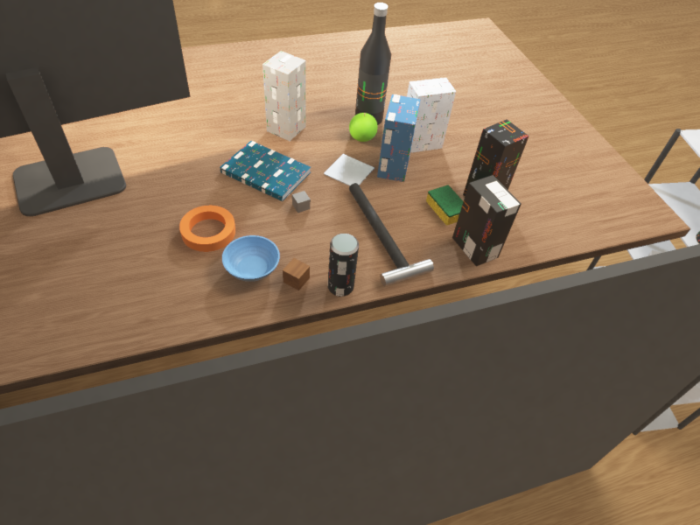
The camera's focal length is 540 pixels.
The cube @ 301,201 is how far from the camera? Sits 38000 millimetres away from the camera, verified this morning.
Roughly 1198 millimetres. The 38000 millimetres figure must have the wrong number or unit.
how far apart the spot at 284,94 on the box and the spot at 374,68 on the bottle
227 millimetres
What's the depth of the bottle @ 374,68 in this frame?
1311 millimetres
